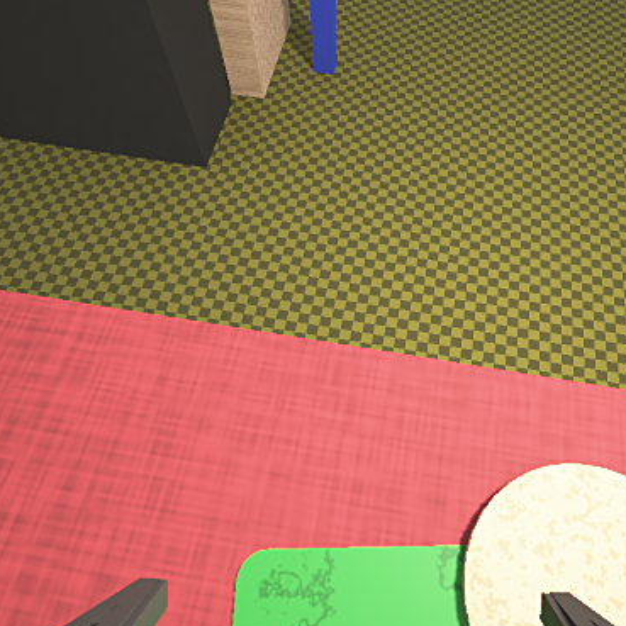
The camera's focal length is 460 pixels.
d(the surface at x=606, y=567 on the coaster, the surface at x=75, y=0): 127 centimeters
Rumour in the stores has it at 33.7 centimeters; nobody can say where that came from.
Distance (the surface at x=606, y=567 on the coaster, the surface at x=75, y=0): 127 centimeters
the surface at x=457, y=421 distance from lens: 20.1 centimeters
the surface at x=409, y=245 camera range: 120.2 centimeters
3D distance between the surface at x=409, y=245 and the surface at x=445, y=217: 13.4 centimeters
